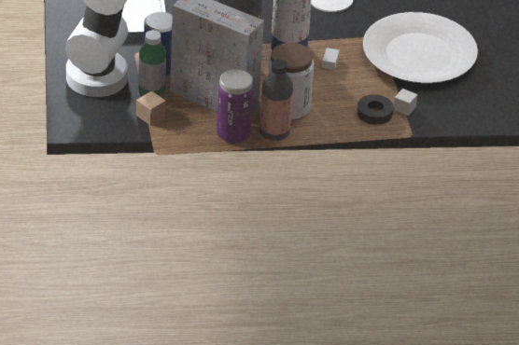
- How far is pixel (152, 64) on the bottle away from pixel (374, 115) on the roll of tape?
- ~45 cm
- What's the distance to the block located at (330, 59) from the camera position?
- I'd estimate 452 cm.
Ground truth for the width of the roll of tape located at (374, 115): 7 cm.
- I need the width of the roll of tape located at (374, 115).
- 7 cm
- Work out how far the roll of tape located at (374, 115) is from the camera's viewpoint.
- 454 cm.
